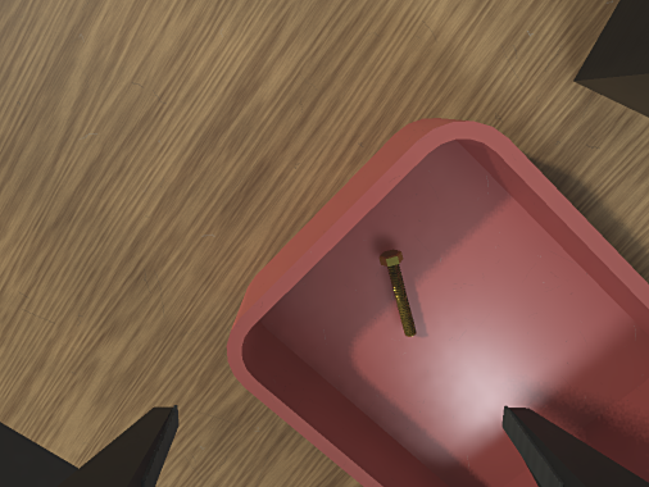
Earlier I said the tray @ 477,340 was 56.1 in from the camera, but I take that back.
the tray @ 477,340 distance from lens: 9.2 in
